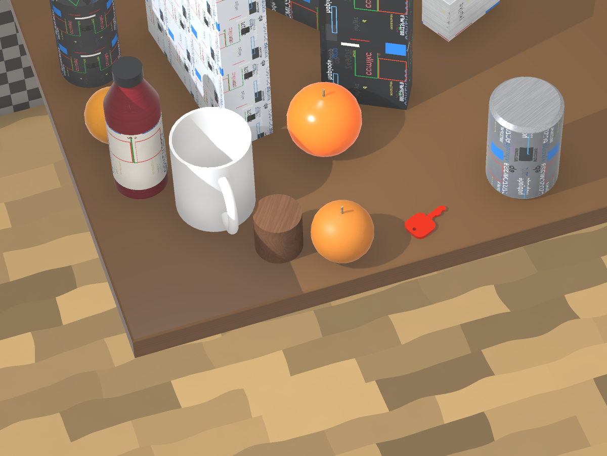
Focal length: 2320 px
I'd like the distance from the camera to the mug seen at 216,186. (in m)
It's roughly 2.28 m from the lens.
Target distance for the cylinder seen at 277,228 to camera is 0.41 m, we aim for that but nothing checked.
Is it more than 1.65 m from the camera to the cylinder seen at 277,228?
yes
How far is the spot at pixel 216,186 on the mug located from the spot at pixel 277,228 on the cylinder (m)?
About 0.07 m, straight-line.
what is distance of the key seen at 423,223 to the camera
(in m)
Close to 2.33 m.
